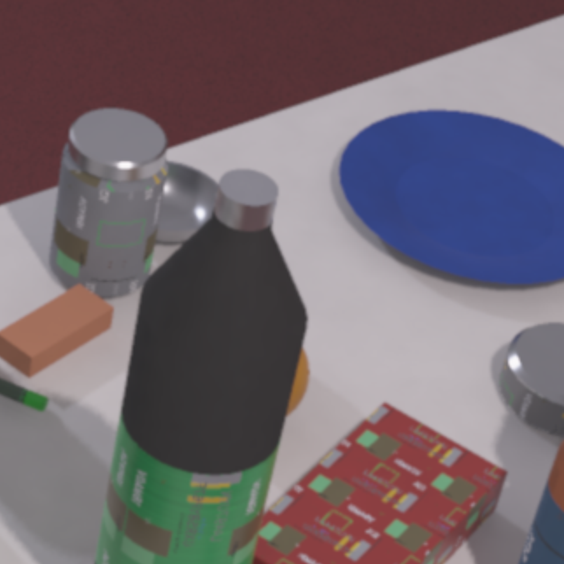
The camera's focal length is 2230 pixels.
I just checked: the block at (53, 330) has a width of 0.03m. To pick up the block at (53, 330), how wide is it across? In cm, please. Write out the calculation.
Real size ≈ 3.0 cm (as stated)
No estimate is needed, so the answer is 3.0 cm.
